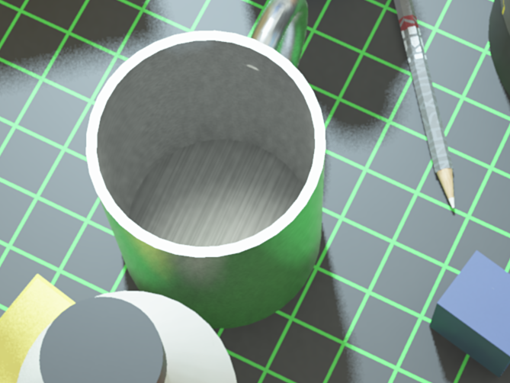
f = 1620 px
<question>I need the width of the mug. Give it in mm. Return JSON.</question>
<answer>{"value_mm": 73}</answer>
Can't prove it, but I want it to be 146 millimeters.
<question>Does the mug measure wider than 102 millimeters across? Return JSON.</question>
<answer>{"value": false}</answer>
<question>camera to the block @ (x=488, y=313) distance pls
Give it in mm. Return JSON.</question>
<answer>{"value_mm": 560}</answer>
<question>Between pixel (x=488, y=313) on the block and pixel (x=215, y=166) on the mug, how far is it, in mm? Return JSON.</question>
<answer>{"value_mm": 121}</answer>
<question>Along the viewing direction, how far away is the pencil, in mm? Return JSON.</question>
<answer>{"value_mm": 622}</answer>
